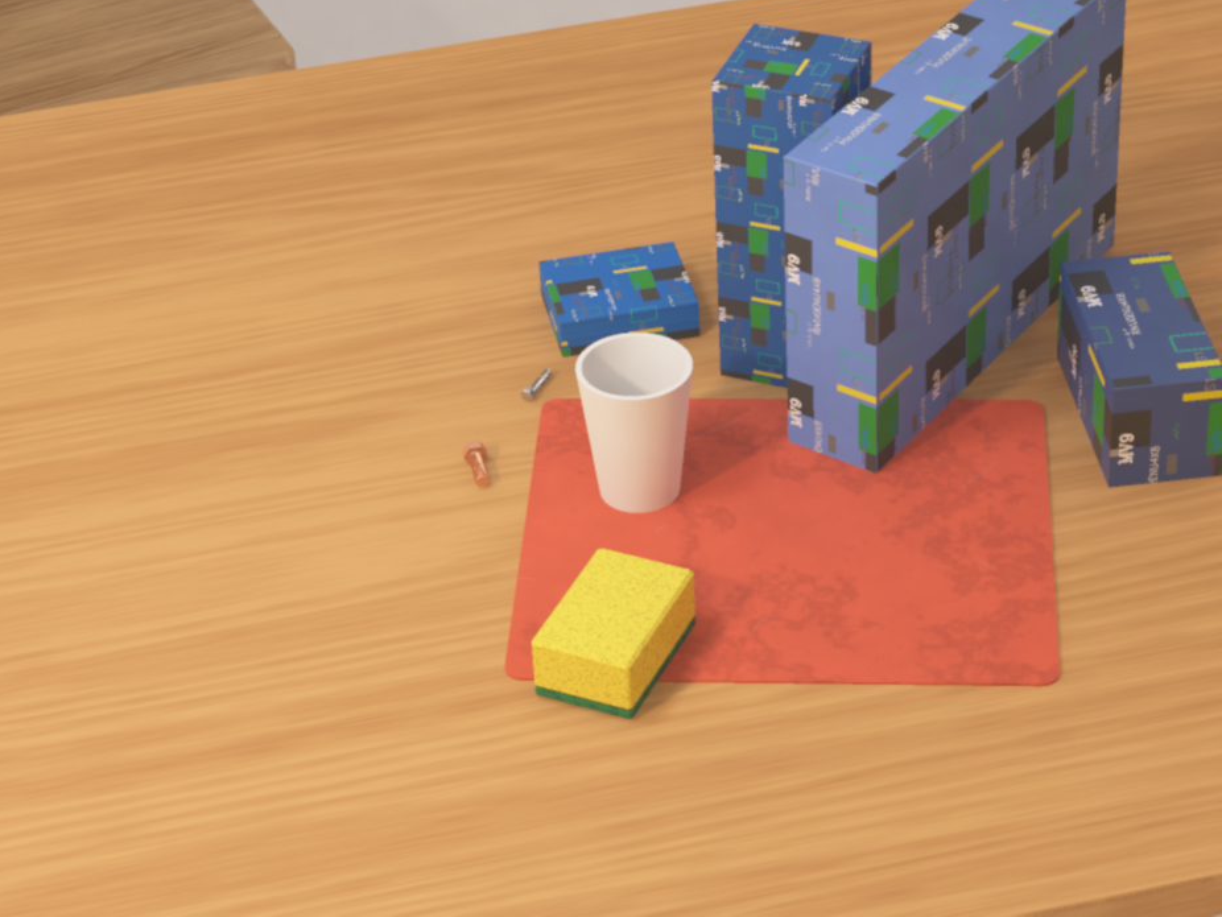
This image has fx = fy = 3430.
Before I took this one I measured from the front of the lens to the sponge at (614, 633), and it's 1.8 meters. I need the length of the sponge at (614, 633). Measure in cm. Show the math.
Distance from the camera = 180.0 cm (as stated)
Edge pixels: (566, 703), (659, 563)
Span in the image = √((659 - 566)² + (703 - 563)²) = 168 px
Actual span = distance from the camera · span in the image / focal length = 180.0 · 168 / 3430 = 8.8 cm
